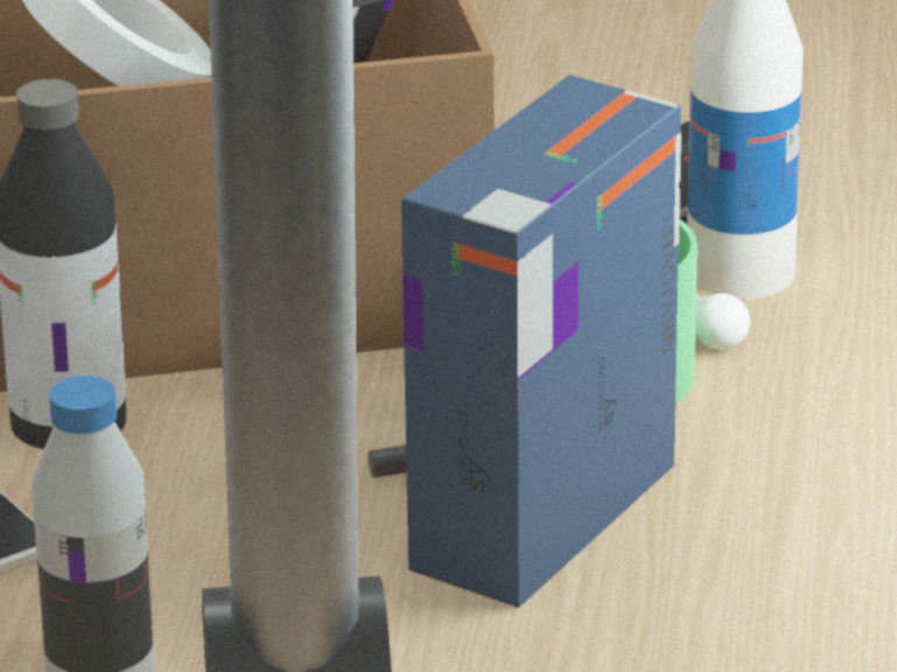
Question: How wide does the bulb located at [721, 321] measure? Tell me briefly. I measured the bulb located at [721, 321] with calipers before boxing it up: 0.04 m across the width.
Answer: For the bulb located at [721, 321], the width is 0.04 m.

